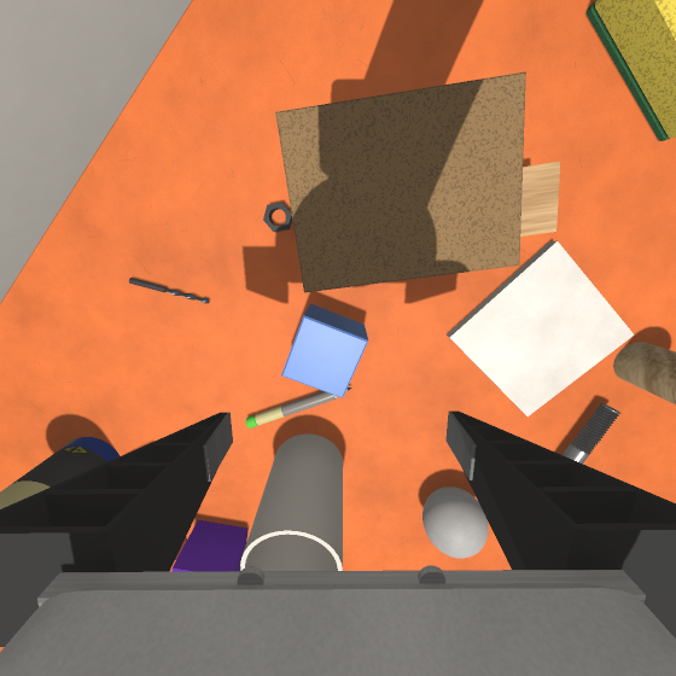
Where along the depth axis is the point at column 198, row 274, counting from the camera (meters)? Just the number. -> 0.256
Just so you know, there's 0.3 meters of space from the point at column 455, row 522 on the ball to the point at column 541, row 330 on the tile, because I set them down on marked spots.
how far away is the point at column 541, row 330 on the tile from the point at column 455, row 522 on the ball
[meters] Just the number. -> 0.3
